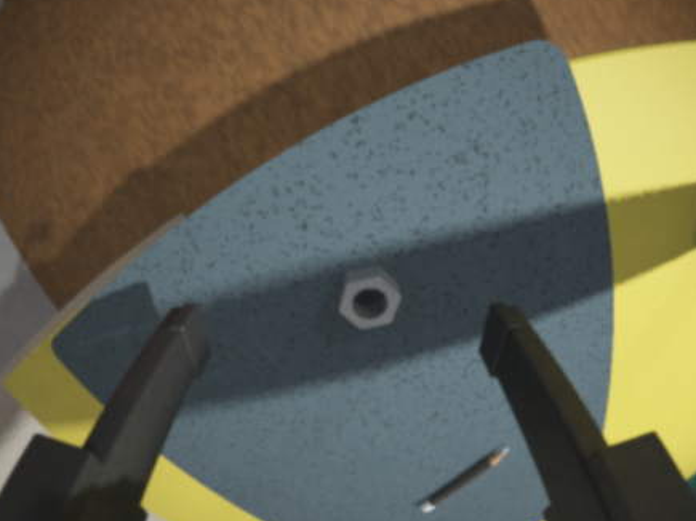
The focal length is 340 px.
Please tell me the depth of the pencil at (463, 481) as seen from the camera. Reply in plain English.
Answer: Close to 0.237m.
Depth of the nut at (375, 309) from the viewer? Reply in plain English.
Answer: Somewhere near 0.163m.
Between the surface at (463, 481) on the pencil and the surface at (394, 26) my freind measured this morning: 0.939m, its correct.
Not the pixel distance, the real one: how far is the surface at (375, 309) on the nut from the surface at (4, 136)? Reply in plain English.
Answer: I get 1.537m.
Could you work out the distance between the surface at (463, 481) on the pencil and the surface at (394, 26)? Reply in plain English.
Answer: It comes to 0.939m.
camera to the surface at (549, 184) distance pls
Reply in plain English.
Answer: The depth is 0.142m.
